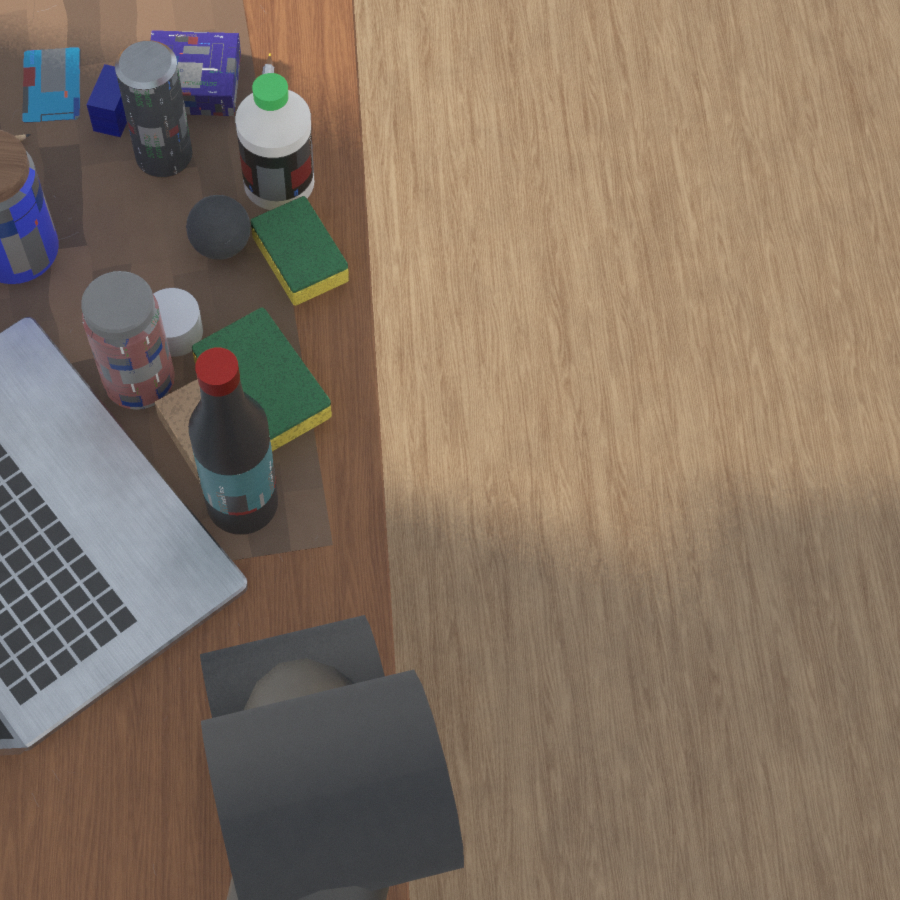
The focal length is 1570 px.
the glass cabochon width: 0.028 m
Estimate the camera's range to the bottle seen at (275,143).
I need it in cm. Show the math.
True span ≈ 6.2 cm
Edges: (239, 145), (311, 136)
Apparent span = √((311 - 239)² + (145 - 136)²) = 73 px
Distance from the camera = focal length × true span / apparent span = 1570 × 6.2 / 73 = 133.3 cm
